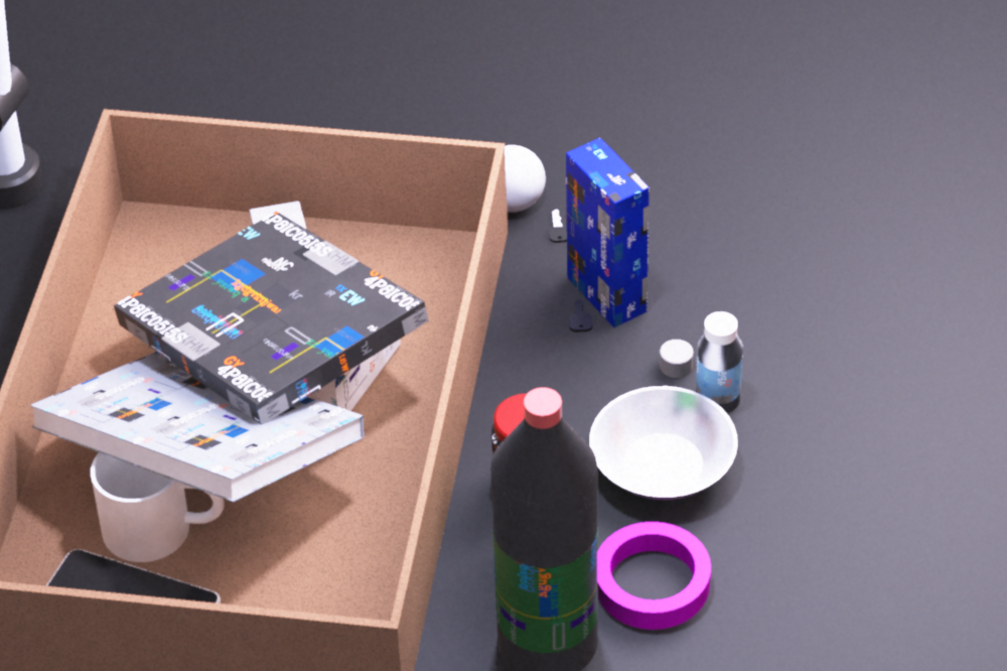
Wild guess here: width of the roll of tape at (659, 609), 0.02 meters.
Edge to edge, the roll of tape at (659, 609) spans 0.1 meters.
